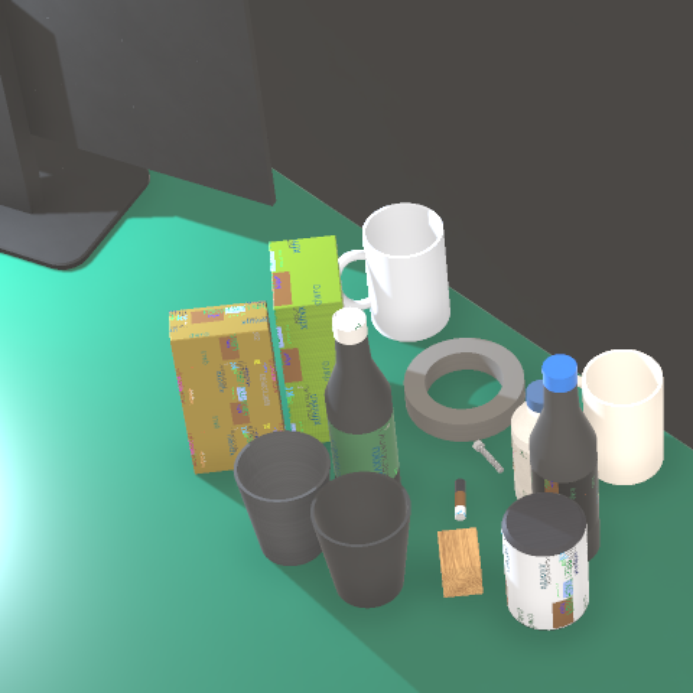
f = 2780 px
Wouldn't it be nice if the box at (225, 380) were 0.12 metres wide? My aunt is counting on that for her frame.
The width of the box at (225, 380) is 0.09 metres.
